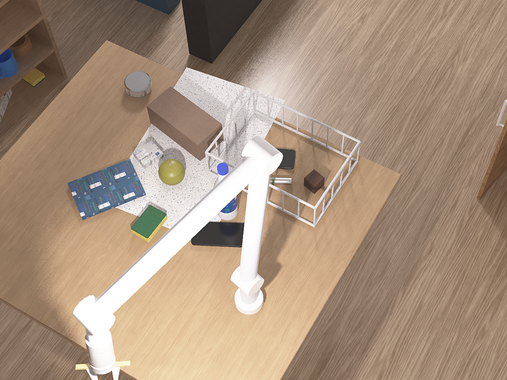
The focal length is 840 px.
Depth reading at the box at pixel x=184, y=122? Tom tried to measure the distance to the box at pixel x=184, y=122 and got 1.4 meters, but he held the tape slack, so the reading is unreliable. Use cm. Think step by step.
Real span ~ 12.5 cm
Edges: (170, 137), (196, 105)
Span in the image = sqrt((196 - 170)**2 + (137 - 105)**2) = 41 px
Depth = focal length * real span / span in the image = 840 * 12.5 / 41 = 256.1 cm
